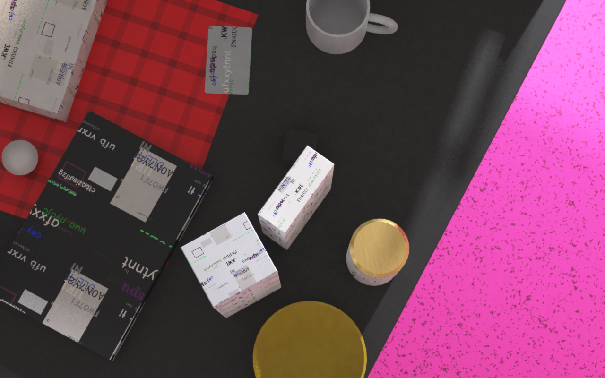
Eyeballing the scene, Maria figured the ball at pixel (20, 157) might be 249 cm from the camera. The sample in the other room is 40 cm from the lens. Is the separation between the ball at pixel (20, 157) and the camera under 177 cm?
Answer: yes
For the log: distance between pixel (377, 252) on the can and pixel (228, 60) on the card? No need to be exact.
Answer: approx. 33 cm
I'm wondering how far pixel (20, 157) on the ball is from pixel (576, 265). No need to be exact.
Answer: approx. 106 cm
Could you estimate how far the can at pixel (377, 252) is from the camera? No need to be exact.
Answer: approx. 136 cm
